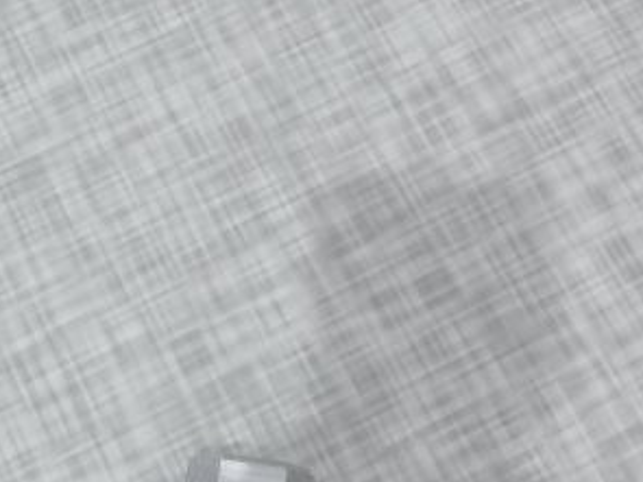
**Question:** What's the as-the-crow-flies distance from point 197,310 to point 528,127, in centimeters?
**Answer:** 7.2

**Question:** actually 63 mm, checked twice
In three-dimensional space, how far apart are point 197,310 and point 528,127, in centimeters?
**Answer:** 6.3

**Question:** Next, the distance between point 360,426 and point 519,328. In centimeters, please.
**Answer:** 3

